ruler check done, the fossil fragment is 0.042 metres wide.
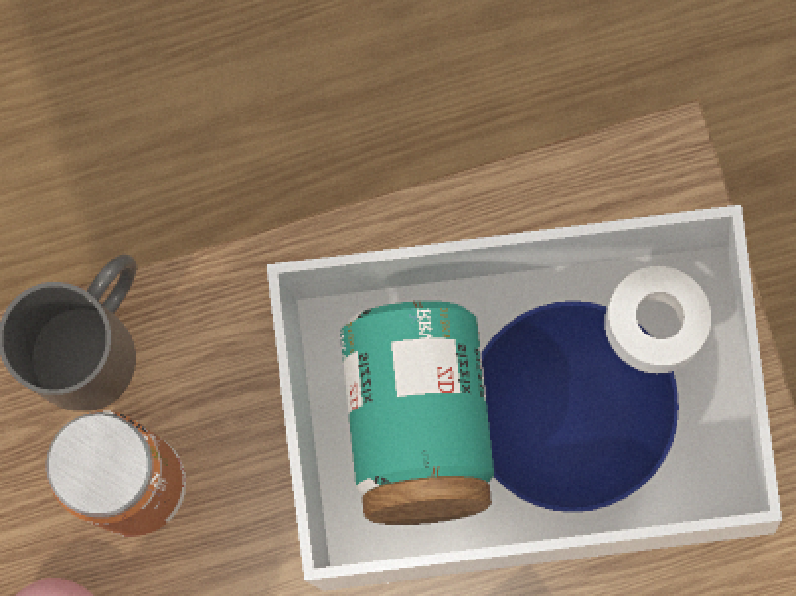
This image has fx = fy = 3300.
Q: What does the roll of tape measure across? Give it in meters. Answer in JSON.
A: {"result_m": 0.07}
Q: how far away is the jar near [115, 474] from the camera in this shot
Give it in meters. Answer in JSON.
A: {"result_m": 2.04}
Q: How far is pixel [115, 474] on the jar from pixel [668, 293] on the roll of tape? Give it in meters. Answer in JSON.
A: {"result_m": 0.37}
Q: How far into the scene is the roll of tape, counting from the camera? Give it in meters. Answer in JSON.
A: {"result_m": 2.12}
